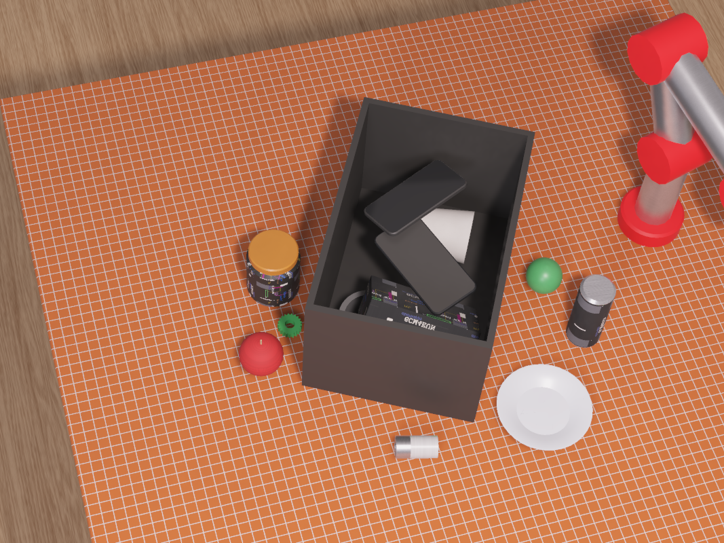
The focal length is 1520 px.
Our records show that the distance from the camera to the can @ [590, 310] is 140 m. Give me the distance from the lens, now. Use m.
140 m can't be right. It looks like about 2.22 m.
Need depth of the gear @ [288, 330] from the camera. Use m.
Estimated at 2.29 m.
